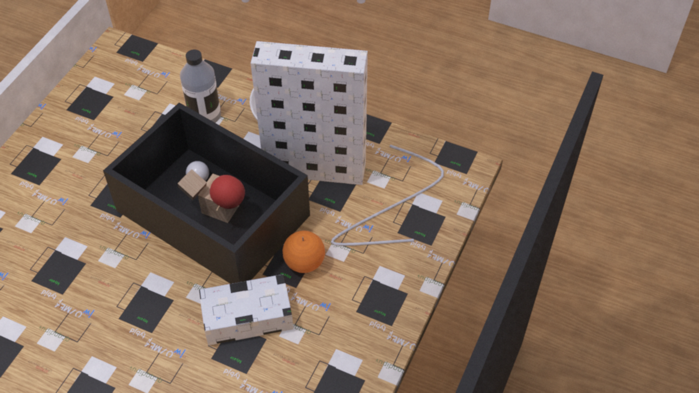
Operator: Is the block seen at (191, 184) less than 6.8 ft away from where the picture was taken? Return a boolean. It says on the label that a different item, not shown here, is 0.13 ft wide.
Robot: True.
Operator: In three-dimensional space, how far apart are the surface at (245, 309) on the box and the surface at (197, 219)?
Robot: 0.8 ft.
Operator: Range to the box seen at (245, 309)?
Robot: 5.1 ft.
